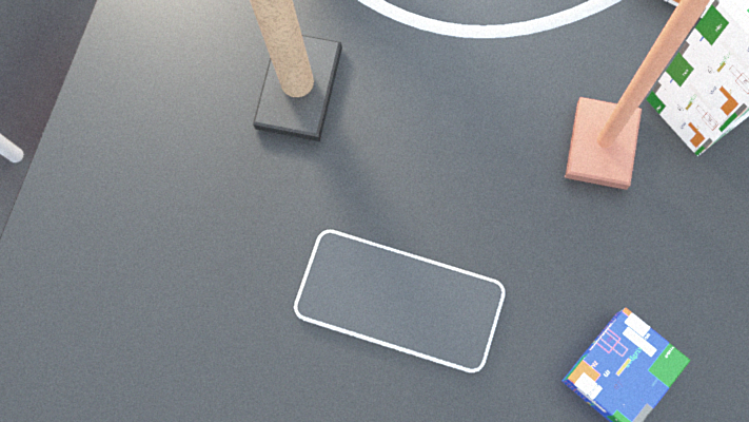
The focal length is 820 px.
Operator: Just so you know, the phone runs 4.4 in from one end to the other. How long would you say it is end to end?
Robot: 4.4 in
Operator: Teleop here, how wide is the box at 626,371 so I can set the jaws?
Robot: roughly 1.8 in
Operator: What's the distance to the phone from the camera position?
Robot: roughly 18.6 in
